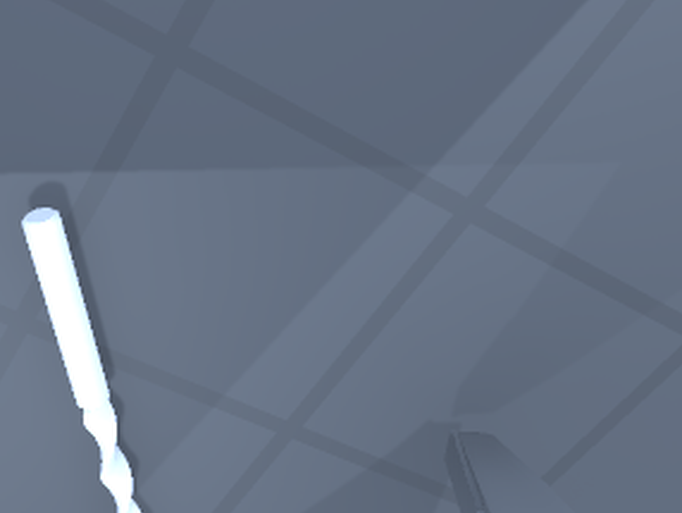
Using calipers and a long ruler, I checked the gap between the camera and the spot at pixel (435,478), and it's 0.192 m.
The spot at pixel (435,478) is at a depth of 0.192 m.
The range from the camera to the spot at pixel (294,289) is 0.159 m.
